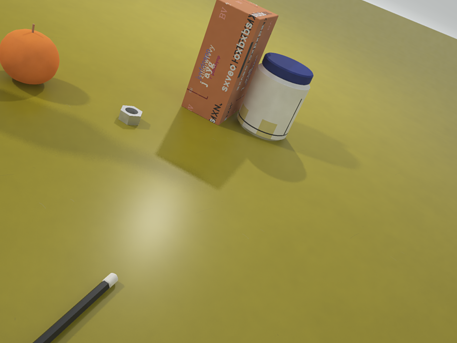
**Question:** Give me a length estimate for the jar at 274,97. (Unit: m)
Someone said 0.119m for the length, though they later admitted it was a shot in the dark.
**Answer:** 0.127

